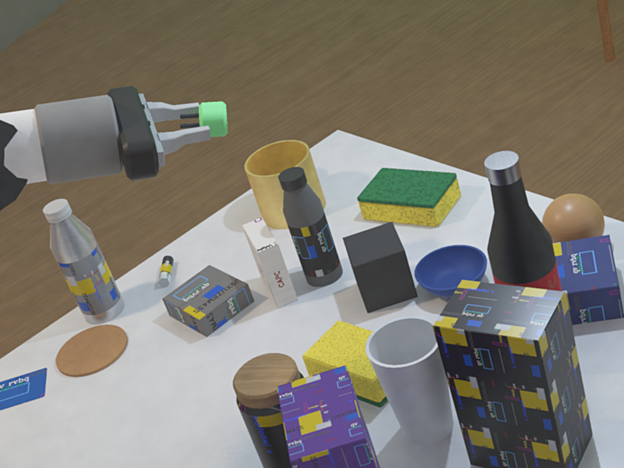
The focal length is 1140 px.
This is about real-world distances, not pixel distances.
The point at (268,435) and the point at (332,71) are 2434 mm apart.
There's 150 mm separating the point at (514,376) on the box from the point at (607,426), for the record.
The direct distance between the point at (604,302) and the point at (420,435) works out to 234 mm.
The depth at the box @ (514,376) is 931 mm.
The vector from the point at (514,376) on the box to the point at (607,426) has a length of 150 mm.
